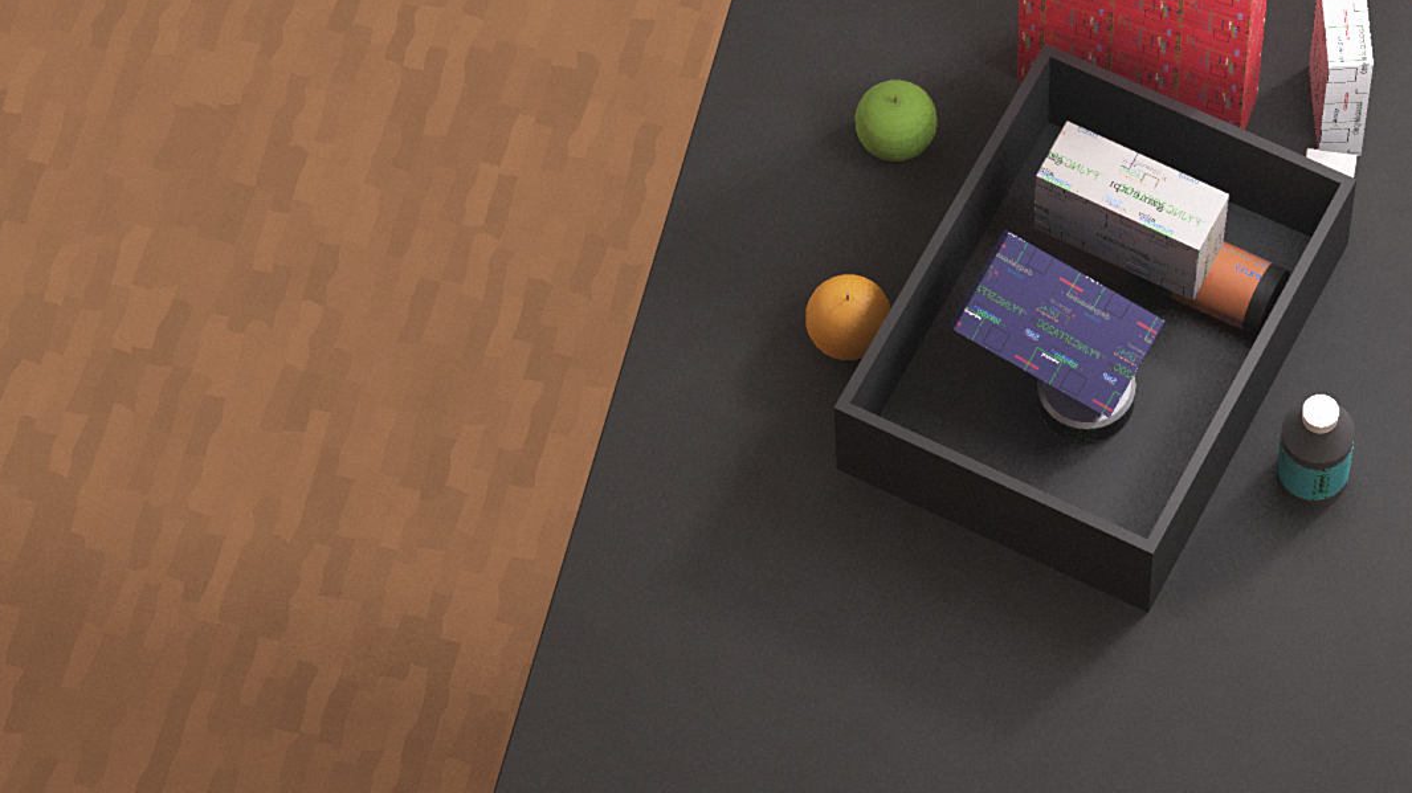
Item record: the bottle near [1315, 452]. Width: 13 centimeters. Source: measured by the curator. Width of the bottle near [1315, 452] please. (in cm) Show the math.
Actual size ≈ 13.0 cm (your figure)
No estimate is needed, so the answer is 13.0 cm.
